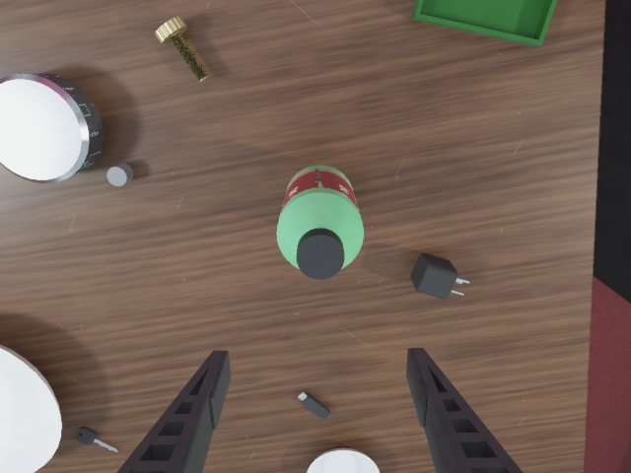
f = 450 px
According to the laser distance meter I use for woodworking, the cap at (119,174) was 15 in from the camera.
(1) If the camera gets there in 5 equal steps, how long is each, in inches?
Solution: It works out to 3 in.
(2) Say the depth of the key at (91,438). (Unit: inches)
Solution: Depth: 19.6 in.
